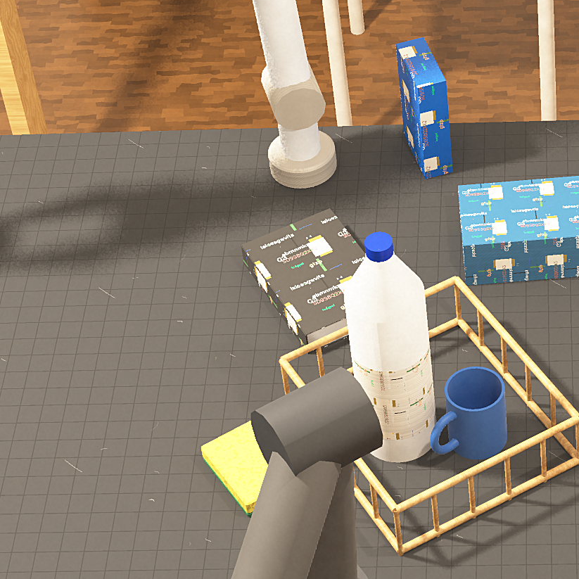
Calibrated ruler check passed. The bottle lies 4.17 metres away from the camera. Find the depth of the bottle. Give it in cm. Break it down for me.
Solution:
Depth: about 417.0 cm (given)
No estimate is needed, so the answer is 417.0 cm.
